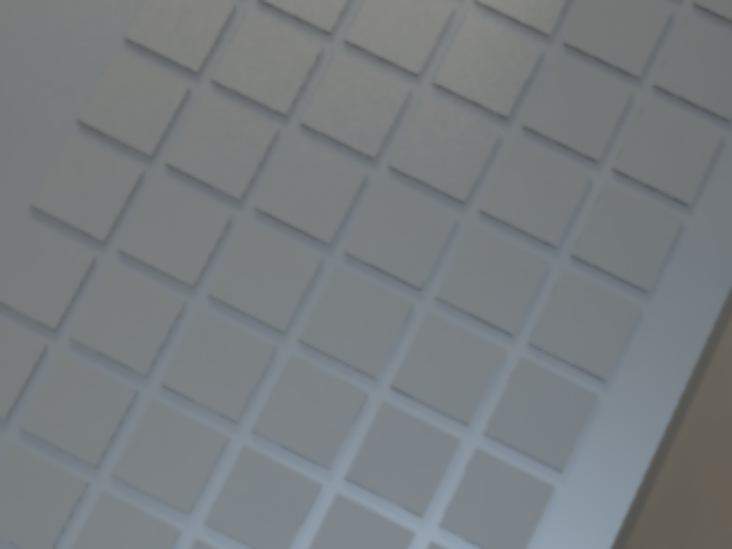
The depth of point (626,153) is 390 millimeters.
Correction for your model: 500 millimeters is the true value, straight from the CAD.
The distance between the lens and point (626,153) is 500 millimeters.
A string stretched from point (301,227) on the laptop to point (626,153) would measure 82 millimeters.
